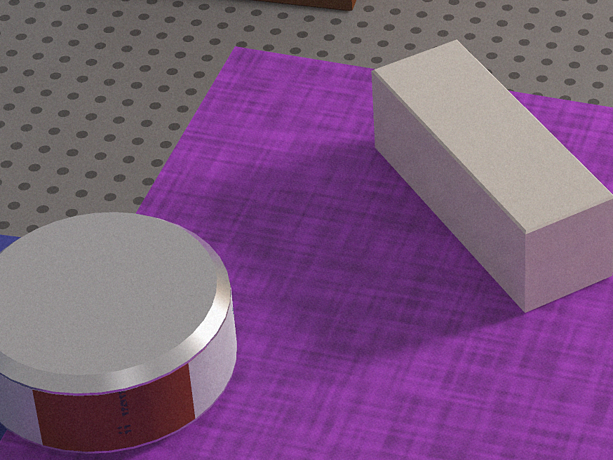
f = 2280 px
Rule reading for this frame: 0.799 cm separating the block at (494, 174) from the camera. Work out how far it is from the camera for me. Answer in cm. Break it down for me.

0.799 cm can't be right, so I'll go by the picture.
Real span ≈ 5.1 cm
Edges: (440, 219), (543, 126)
Span in pixels = √((543 − 440)² + (219 − 126)²) = 139 px
Depth = focal length × real span / span in pixels = 2280 × 5.1 / 139 = 83.7 cm
